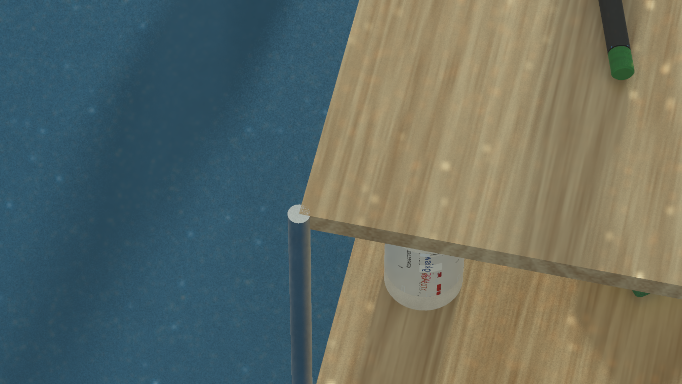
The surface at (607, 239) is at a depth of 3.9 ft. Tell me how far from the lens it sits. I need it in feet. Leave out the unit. 3.9
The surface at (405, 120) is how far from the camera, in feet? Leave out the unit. 4
